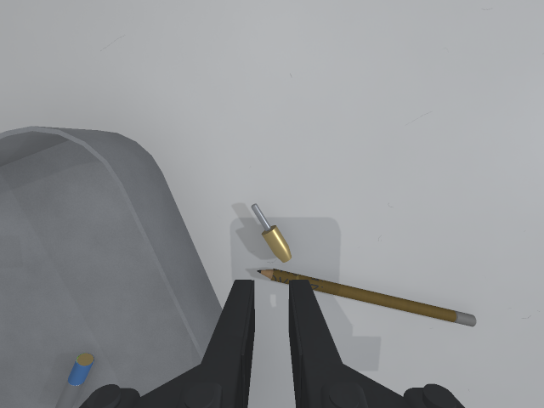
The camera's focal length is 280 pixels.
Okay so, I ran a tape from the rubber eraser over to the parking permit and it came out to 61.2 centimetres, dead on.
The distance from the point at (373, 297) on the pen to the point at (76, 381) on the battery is 20.2 centimetres.
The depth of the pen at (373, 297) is 17.3 centimetres.
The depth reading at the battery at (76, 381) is 18.2 centimetres.
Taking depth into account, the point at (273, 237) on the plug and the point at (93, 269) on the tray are 11.7 centimetres apart.
